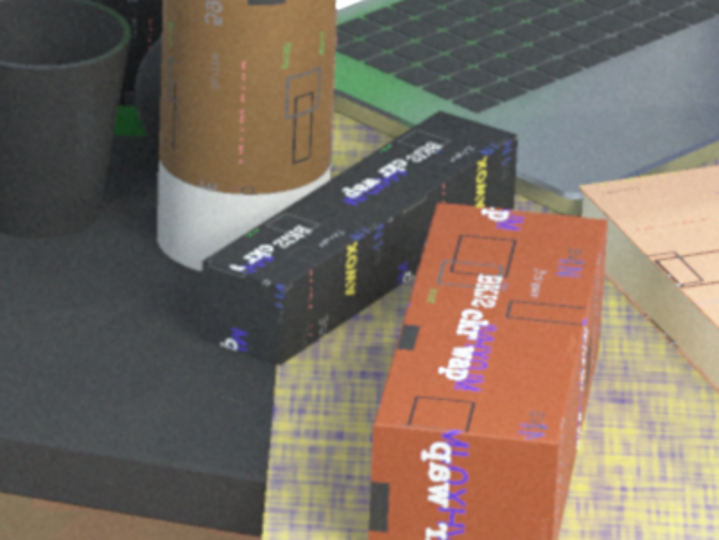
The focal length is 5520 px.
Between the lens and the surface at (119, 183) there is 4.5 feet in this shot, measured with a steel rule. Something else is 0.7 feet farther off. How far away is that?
5.2 feet

